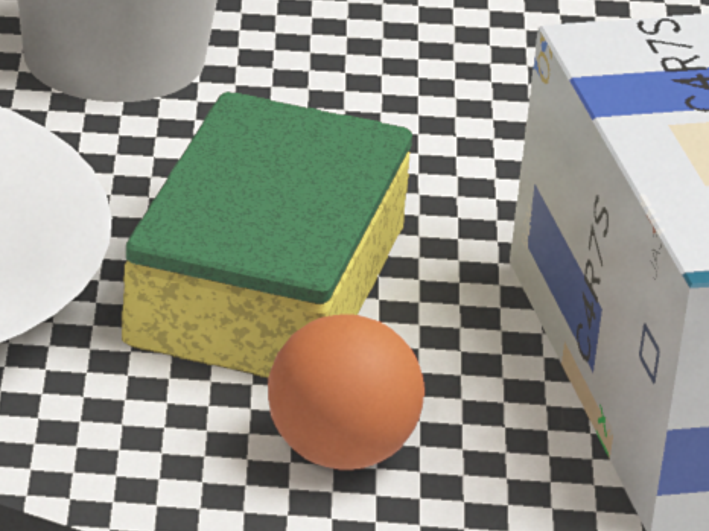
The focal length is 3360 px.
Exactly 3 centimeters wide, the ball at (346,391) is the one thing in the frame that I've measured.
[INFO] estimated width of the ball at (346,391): 3 centimeters.
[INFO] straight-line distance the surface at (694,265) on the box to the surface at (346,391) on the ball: 7 centimeters.
